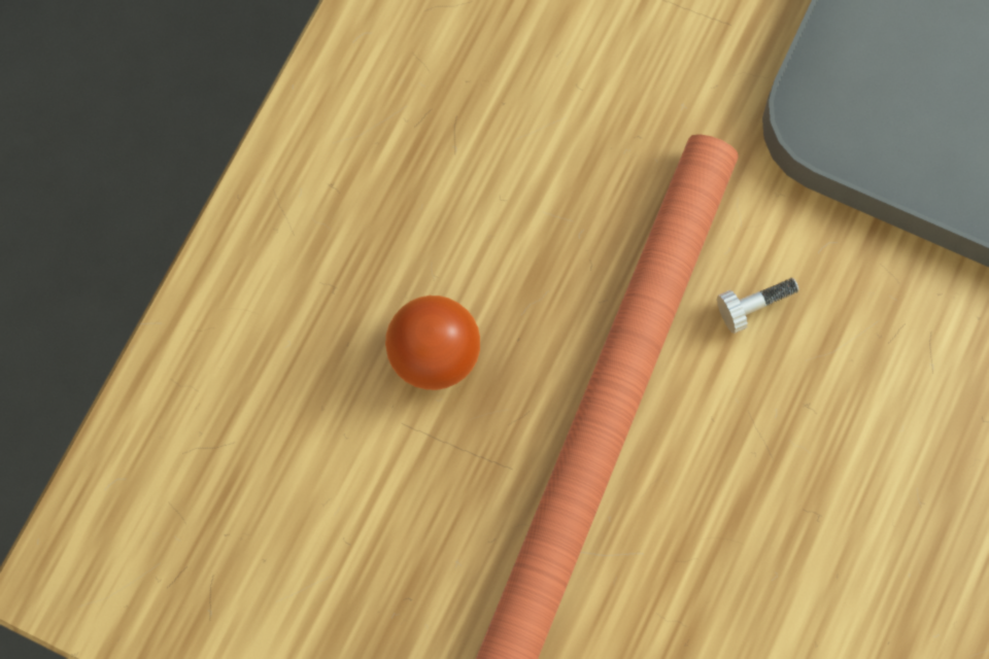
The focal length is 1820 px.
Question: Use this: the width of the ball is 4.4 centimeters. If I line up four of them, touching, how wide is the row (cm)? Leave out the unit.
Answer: 17.6

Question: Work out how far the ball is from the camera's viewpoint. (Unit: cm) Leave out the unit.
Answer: 84.6

